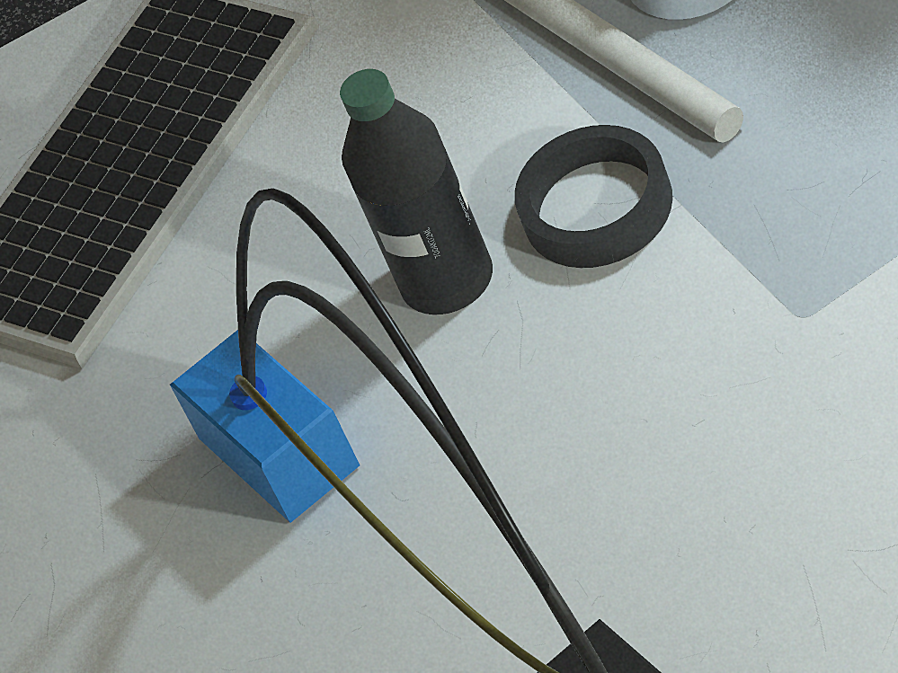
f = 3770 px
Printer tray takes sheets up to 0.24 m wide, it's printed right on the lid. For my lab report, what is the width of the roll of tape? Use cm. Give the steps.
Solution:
Depth ≈ 233.6 cm
Endpoints: (521, 223), (665, 169)
Size in pixels = sqrt((665 - 521)^2 + (223 - 169)^2) = 154 px
True size = depth * size in pixels / focal length = 233.6 * 154 / 3770 = 9.5 cm
